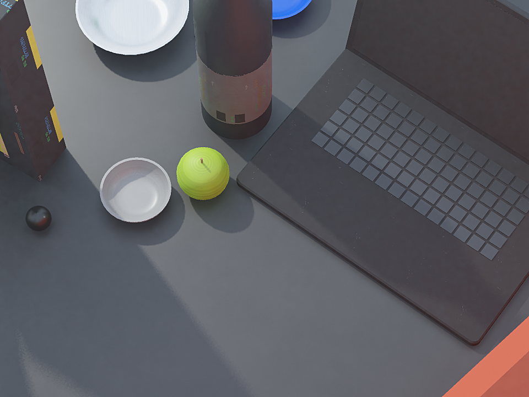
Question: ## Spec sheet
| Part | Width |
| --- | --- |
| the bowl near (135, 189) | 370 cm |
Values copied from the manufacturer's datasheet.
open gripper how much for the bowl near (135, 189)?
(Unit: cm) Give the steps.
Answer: 370 cm can't be right, so I'll go by the picture.
Distance ≈ 163.5 cm
Edge pixels: (100, 190), (171, 190)
Size in the image = 171 - 100 = 71 px
Focal length ≈ 1360 px
Physical size = distance × size in the image / focal length = 163.5 × 71 / 1360 = 8.5 cm
